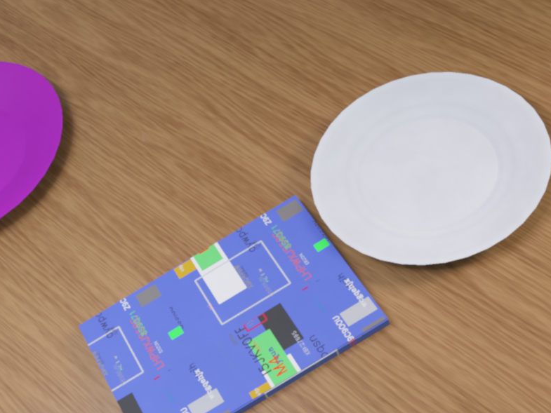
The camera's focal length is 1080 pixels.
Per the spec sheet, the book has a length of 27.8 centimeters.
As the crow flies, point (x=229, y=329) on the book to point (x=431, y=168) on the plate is 27.9 centimeters.
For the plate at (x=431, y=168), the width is 25 centimeters.
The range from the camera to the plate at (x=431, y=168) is 116.5 centimeters.
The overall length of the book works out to 27.8 centimeters.
